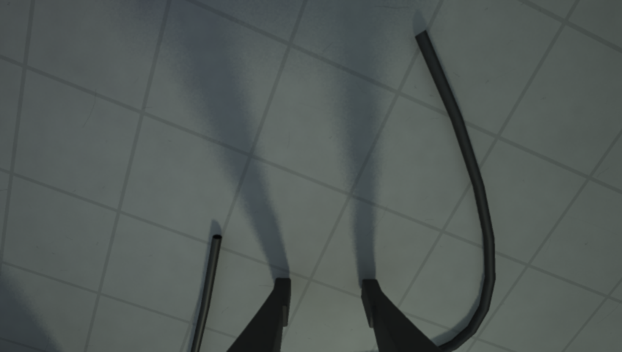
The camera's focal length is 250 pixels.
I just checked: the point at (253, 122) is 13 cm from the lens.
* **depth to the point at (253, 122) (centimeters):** 13
